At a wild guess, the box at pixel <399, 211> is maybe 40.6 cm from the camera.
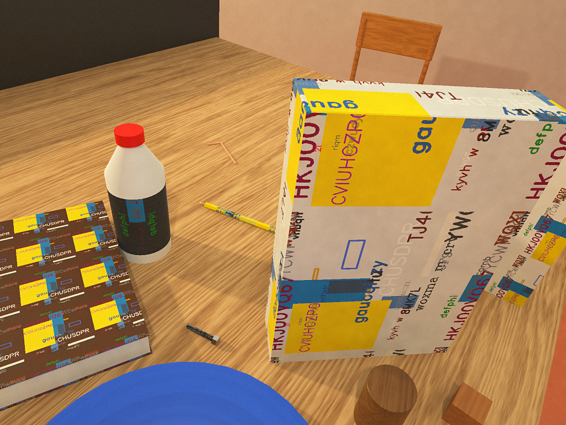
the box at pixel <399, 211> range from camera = 31.6 cm
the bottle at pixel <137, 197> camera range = 45.5 cm
